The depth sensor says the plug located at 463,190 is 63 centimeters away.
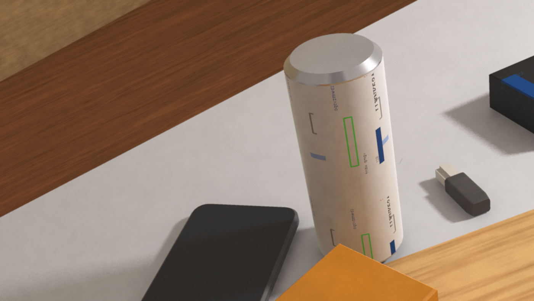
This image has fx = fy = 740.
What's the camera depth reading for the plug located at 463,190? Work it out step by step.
Depth ≈ 63.0 cm (as stated)
There's nothing to calculate: the depth is 63.0 cm.
